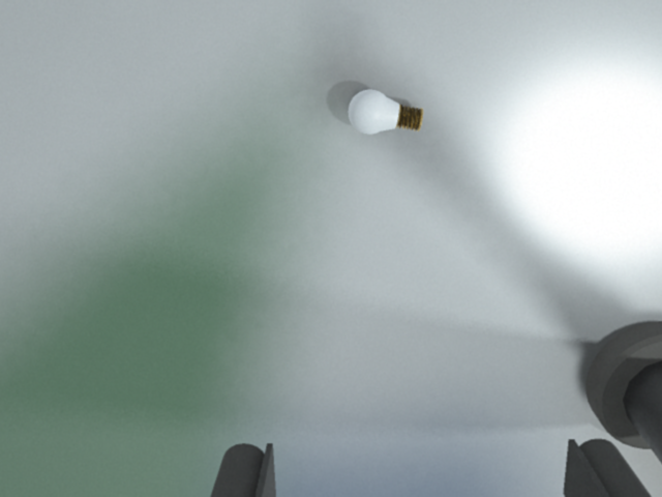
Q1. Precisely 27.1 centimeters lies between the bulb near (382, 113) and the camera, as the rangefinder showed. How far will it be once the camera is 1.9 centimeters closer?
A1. 25.2 centimeters

